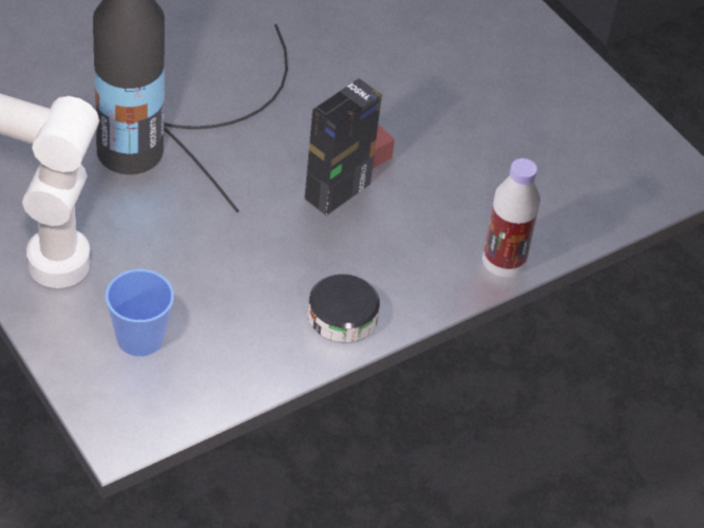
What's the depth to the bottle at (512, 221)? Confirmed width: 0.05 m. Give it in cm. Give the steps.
Physical size ≈ 5.0 cm (from the question)
Opposite edges: (492, 213), (535, 222)
Size in the image = sqrt((535 - 492)^2 + (222 - 213)^2) = 44 px
Focal length ≈ 1880 px
Depth = focal length * physical size / size in the image = 1880 * 5.0 / 44 = 213.6 cm
